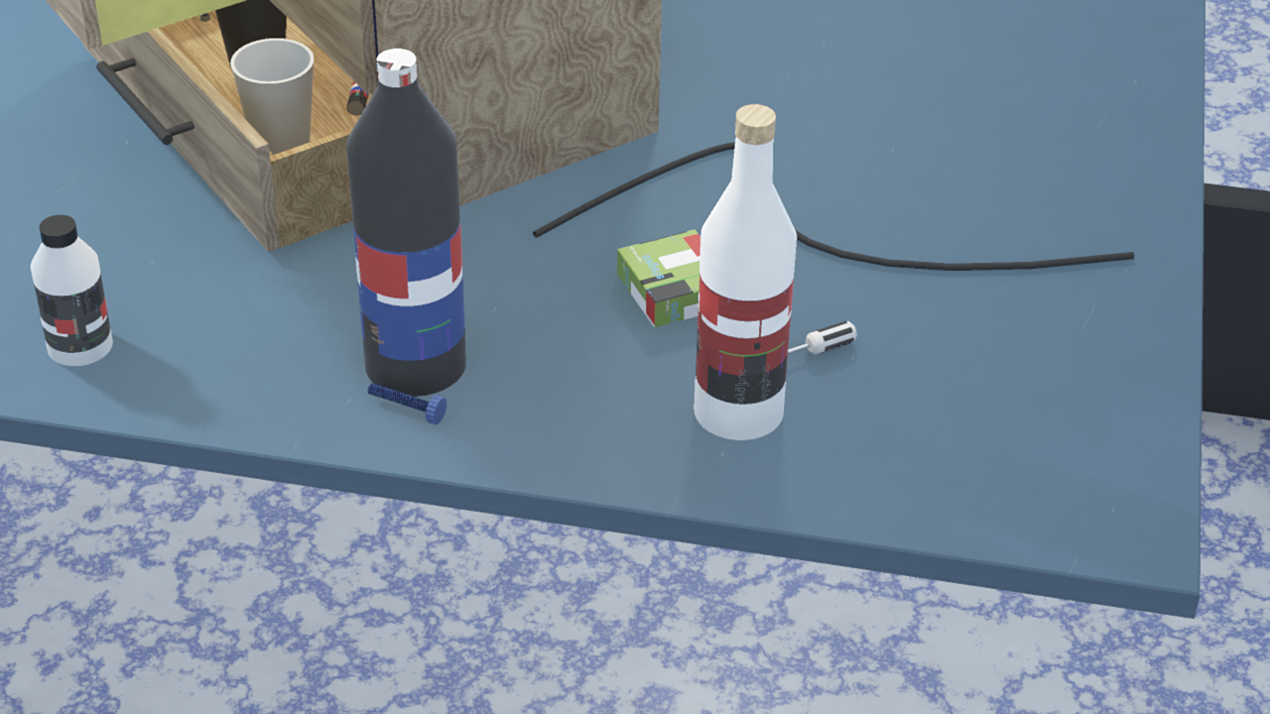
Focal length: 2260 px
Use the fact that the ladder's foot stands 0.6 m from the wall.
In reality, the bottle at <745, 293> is 0.07 m wide.
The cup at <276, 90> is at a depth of 2.09 m.
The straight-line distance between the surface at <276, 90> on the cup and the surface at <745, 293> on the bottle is 0.55 m.
